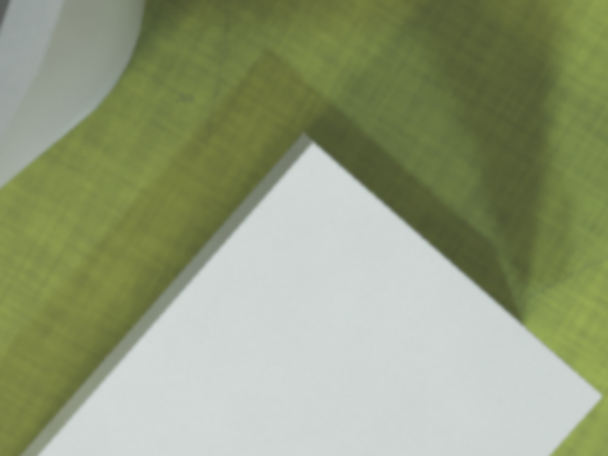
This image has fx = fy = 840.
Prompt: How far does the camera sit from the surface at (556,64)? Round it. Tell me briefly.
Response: That's 15 centimetres.

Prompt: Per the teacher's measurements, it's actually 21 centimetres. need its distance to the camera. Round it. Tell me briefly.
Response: The camera is 21 centimetres from the surface at (556,64).

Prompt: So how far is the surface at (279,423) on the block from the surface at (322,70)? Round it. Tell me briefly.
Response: I get 9 centimetres.

